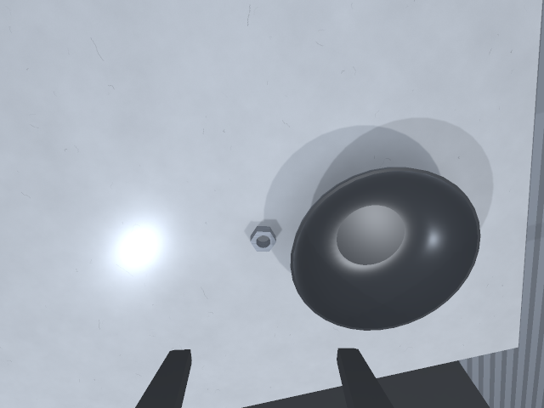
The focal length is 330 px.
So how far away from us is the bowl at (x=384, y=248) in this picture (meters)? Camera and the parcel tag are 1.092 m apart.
Maybe 0.391 m.

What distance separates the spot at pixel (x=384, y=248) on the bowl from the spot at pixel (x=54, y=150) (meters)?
I'd say 0.376 m.

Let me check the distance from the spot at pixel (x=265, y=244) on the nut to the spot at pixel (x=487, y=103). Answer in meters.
Roughly 0.275 m in a straight line.

